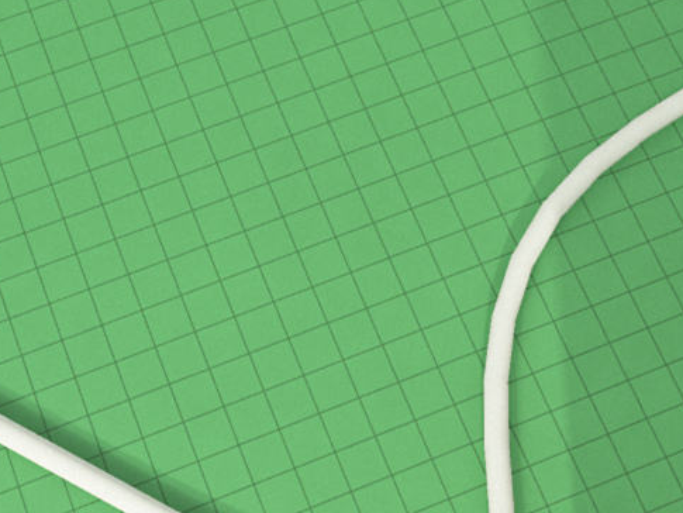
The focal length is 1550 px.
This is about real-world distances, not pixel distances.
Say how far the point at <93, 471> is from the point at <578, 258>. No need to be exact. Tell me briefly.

Roughly 12 cm in a straight line.

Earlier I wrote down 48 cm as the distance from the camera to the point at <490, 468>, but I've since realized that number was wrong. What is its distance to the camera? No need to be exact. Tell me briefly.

Approximately 33 cm.

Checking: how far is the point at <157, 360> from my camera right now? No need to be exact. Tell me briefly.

35 cm, roughly.

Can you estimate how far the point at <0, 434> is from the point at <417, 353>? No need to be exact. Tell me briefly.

approx 9 cm

